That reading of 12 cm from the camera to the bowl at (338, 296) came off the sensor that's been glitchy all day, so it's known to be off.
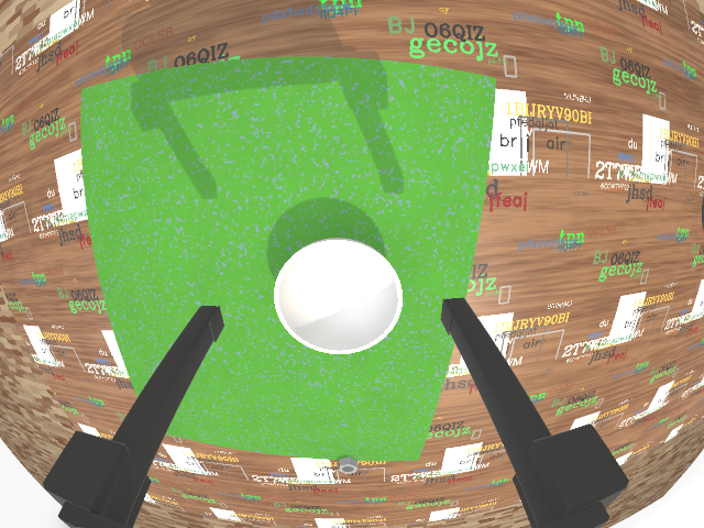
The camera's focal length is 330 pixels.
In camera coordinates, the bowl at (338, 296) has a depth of 24 cm.
